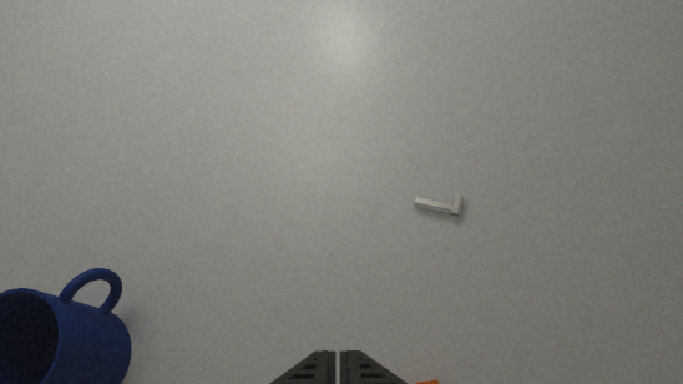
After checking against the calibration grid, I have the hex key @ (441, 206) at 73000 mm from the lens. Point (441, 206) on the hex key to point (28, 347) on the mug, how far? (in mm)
388 mm
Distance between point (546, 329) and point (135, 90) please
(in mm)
481 mm
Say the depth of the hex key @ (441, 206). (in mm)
That 73000 mm doesn't fit this picture. I'd estimate 482 mm.
